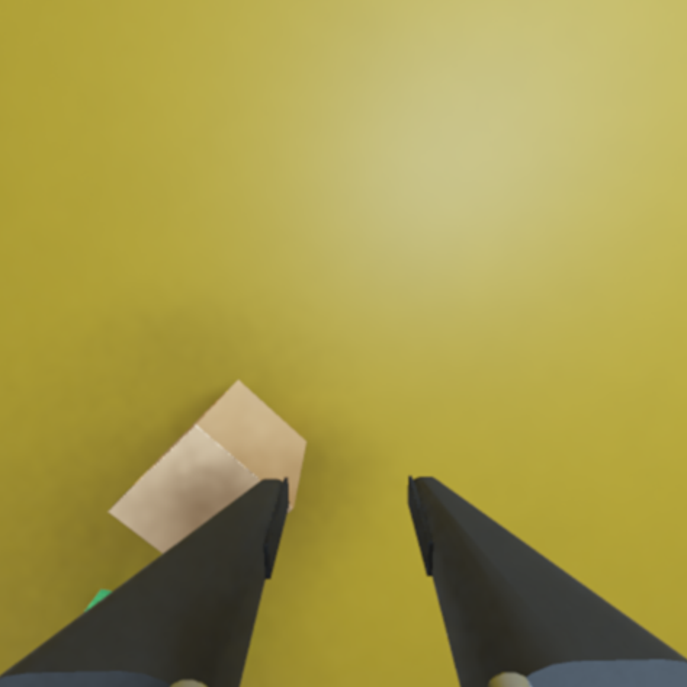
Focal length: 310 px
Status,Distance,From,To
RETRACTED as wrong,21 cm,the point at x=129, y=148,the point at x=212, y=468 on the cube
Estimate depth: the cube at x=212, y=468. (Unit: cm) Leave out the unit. 13.4
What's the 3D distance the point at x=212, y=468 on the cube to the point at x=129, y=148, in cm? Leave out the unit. 15.9
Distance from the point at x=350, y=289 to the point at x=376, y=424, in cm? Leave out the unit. 8.1
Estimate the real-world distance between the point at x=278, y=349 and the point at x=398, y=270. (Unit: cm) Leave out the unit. 8
